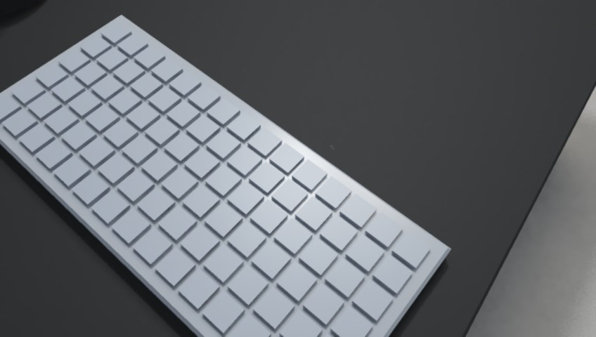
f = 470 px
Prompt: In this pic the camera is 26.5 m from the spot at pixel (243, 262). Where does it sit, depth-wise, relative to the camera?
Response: About 26.5 centimetres, going by the photo. Is 26.5 m a typo?

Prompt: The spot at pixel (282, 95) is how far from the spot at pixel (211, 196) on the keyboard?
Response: ~10.3 centimetres.

